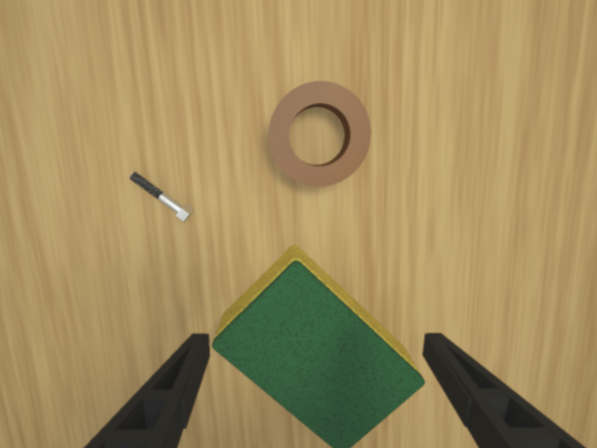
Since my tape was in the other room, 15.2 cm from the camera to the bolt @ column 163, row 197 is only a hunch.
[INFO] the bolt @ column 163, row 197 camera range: 19.8 cm
